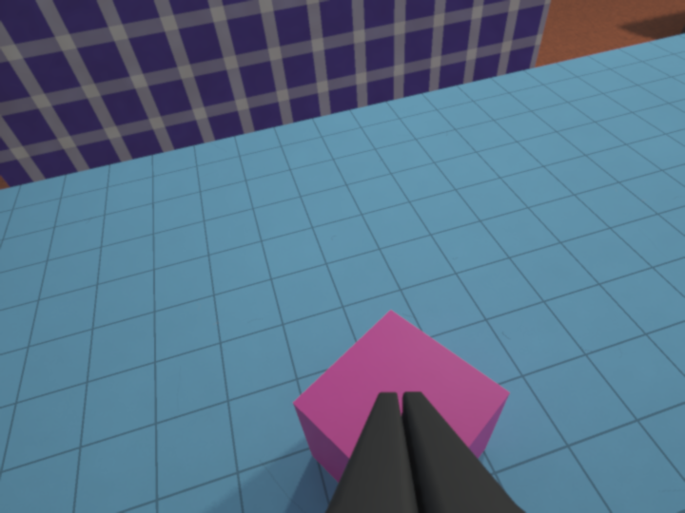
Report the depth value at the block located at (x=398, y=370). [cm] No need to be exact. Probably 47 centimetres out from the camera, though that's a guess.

11 centimetres

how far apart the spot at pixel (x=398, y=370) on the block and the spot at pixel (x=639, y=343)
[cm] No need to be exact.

10 centimetres

